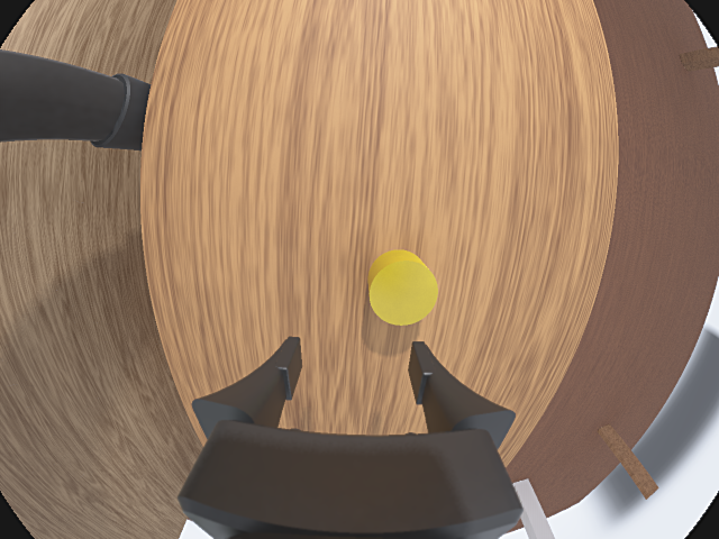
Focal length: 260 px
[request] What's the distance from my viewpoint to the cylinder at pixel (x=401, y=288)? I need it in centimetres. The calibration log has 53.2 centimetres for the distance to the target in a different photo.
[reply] 19.2 centimeters
